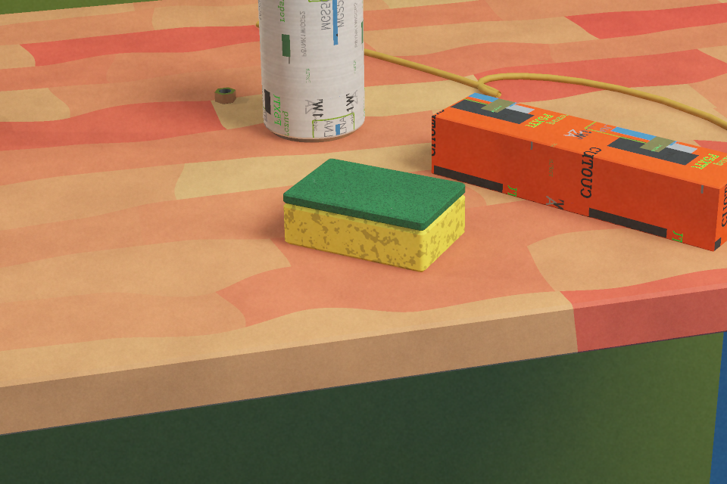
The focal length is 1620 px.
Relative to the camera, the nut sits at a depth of 109.5 cm.
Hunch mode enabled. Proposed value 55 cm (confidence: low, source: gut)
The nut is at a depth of 109.5 cm.
